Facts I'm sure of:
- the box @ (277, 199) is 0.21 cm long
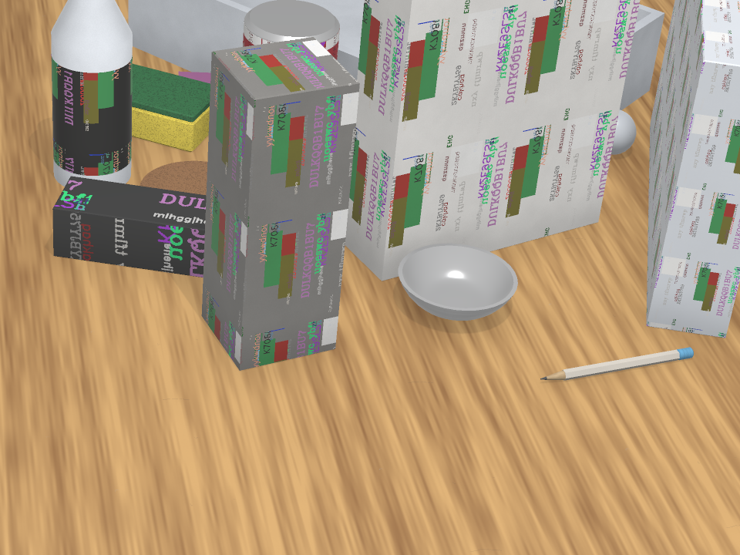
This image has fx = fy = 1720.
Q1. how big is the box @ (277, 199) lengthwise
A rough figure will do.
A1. Roughly 0.21 meters. The 0.21 cm figure must have the wrong number or unit.

